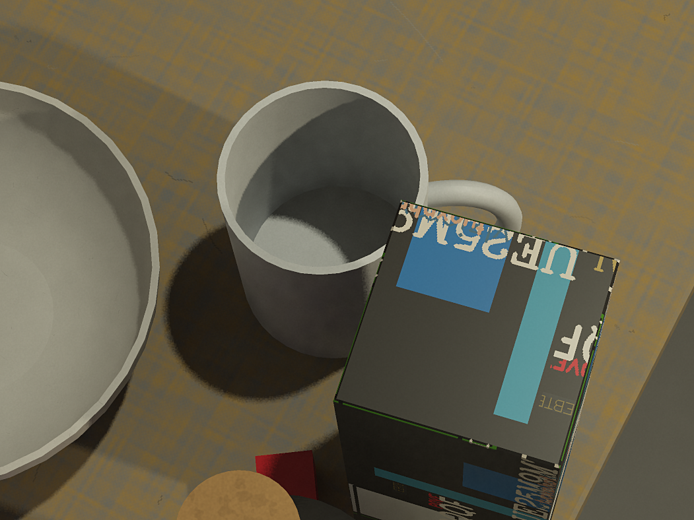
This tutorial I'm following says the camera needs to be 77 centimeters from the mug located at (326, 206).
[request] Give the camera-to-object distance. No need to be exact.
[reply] 79 centimeters from the camera.
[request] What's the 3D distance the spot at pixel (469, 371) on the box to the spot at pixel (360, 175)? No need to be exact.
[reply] Roughly 23 centimeters.
